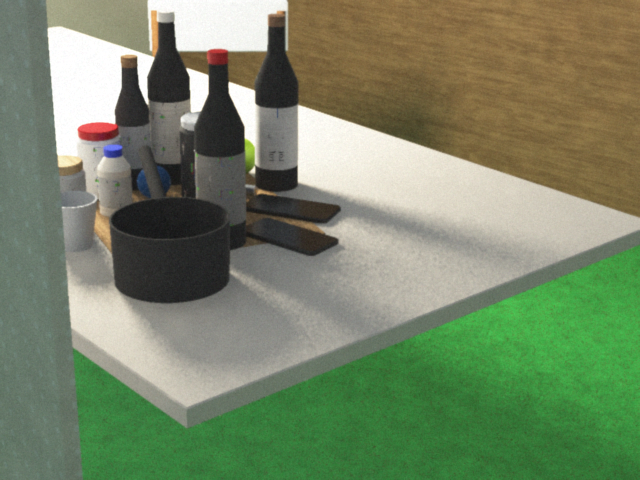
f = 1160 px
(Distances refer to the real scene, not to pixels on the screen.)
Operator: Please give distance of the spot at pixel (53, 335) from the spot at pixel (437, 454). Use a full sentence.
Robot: Taking depth into account, the spot at pixel (53, 335) and the spot at pixel (437, 454) are 171 cm apart.
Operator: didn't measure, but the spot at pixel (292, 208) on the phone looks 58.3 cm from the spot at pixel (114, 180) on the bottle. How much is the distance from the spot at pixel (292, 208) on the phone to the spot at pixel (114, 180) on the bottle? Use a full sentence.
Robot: The Euclidean distance from the spot at pixel (292, 208) on the phone to the spot at pixel (114, 180) on the bottle measures 29.4 cm.
